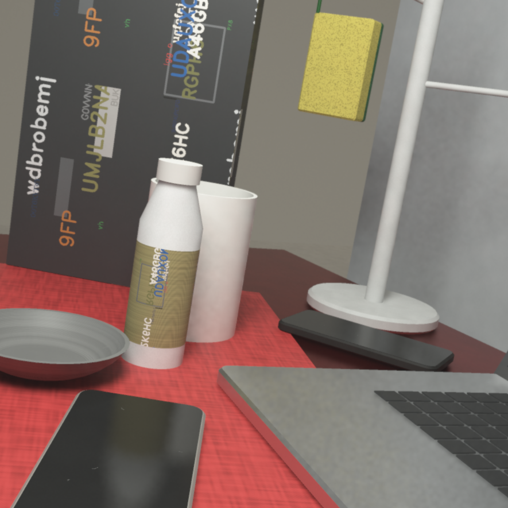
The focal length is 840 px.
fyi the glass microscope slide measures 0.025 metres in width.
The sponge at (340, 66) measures 0.07 metres across.
